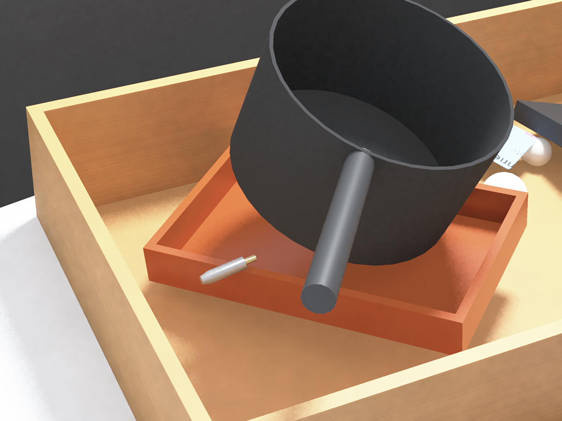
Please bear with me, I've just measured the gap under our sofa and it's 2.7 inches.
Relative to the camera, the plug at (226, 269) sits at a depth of 39 inches.
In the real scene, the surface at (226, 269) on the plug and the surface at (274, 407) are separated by 4 inches, point to point.
